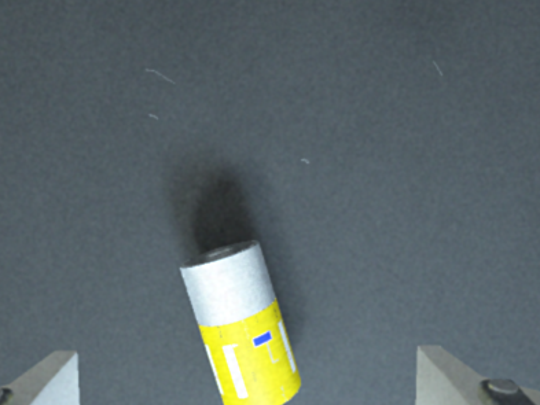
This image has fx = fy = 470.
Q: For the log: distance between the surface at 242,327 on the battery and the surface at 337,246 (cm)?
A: 5.9 cm.
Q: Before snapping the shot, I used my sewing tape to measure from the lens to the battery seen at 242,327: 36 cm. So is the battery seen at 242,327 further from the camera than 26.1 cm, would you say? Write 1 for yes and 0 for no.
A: 1
